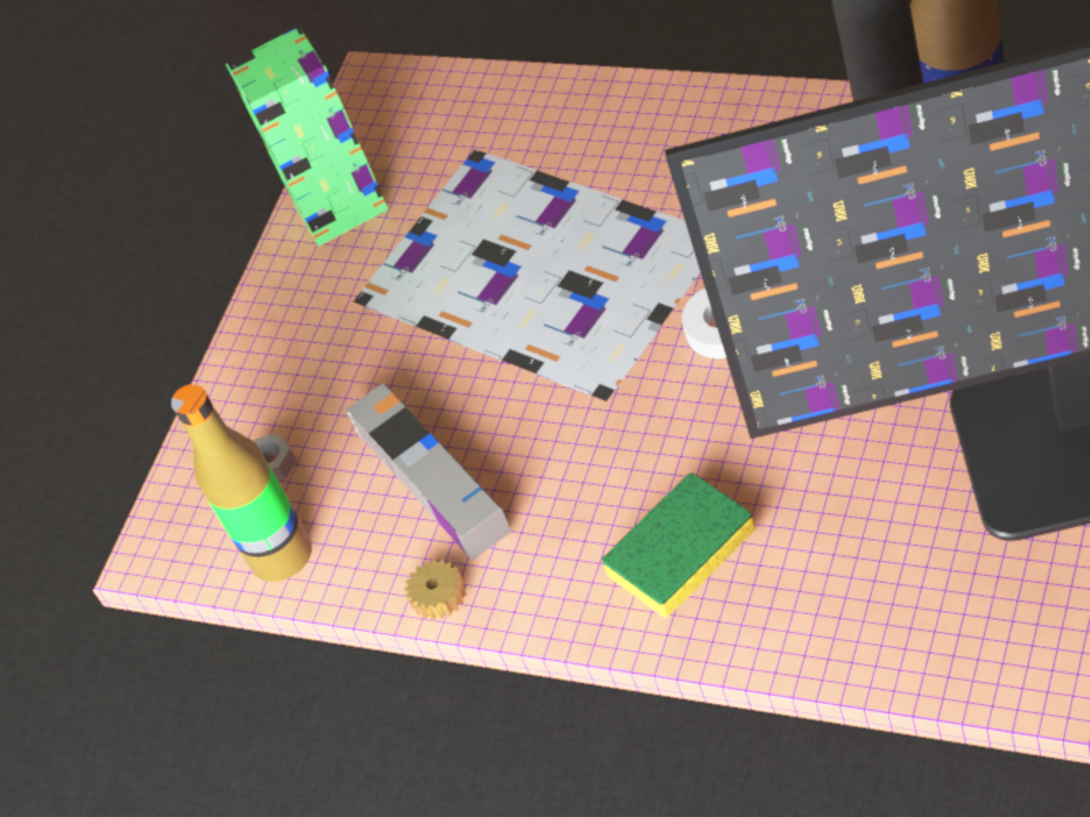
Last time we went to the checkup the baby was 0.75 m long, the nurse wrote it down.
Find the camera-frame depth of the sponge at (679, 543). Its depth is about 2.04 m.
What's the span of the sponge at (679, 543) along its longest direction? I make the sponge at (679, 543) about 0.12 m.
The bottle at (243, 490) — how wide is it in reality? Close to 0.06 m.
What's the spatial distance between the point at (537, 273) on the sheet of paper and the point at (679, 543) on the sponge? Straight line: 0.37 m.
